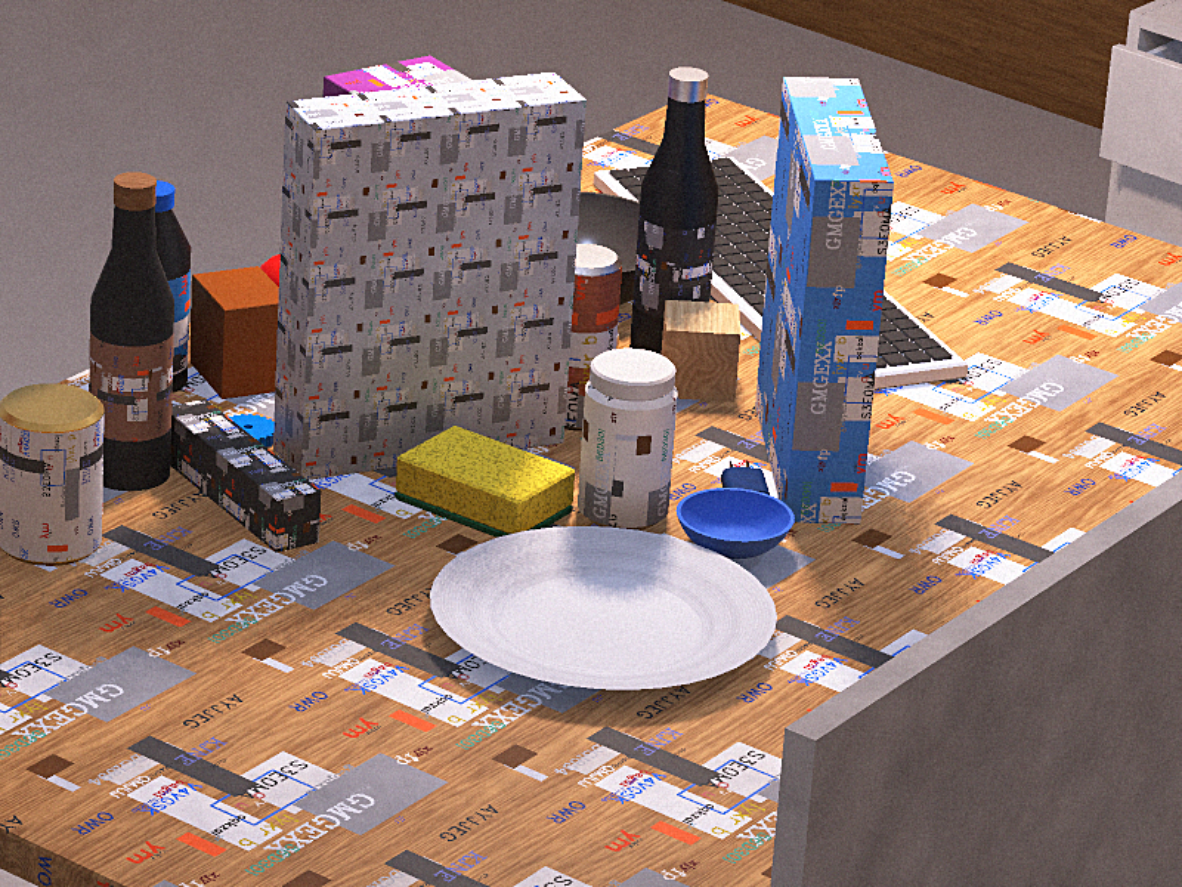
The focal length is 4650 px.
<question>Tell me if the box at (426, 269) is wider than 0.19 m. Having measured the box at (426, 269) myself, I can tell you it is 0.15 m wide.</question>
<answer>No.</answer>
